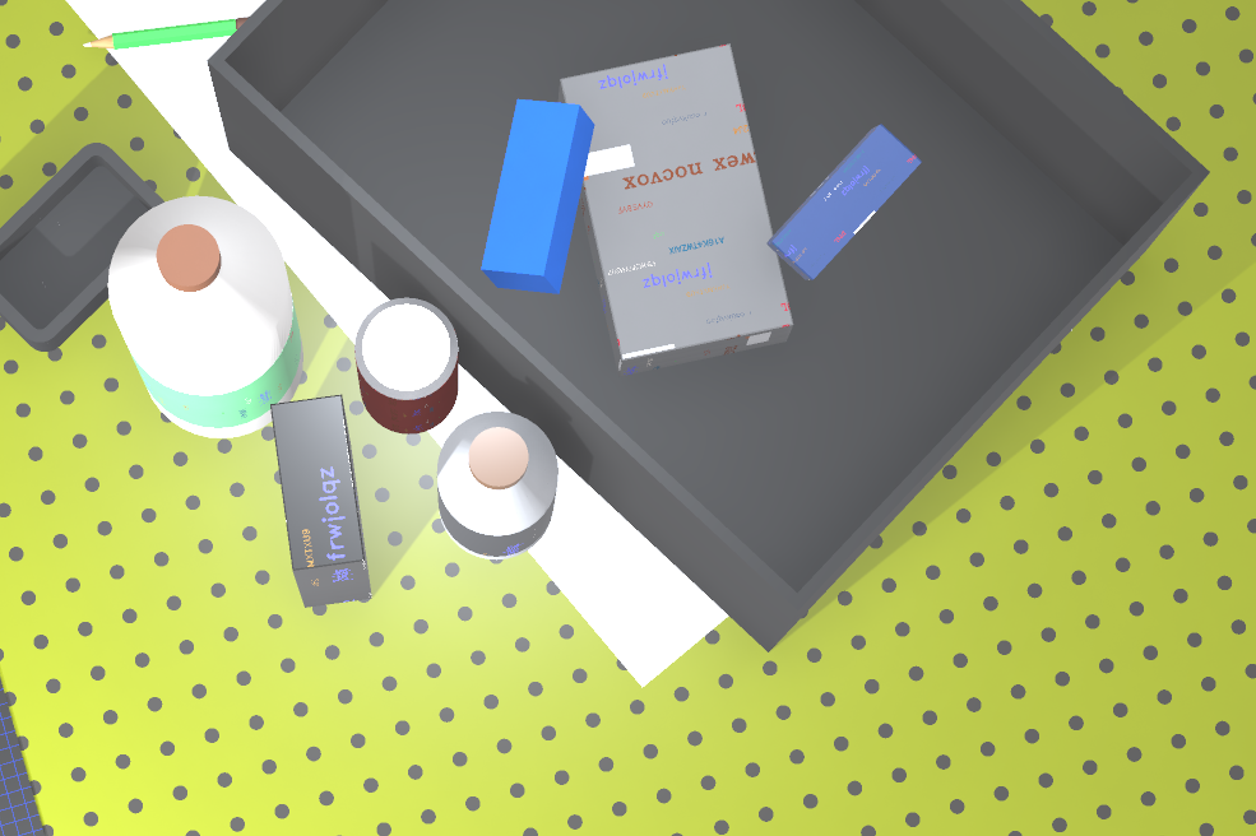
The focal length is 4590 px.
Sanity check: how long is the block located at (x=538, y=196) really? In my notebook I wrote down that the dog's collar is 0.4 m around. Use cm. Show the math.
Depth ≈ 241.0 cm
Opposite edges: (518, 289), (557, 103)
Size in the image = √((557 - 518)² + (289 - 103)²) = 190 px
Physical size = depth · size in the image / focal length = 241.0 · 190 / 4590 = 10.0 cm
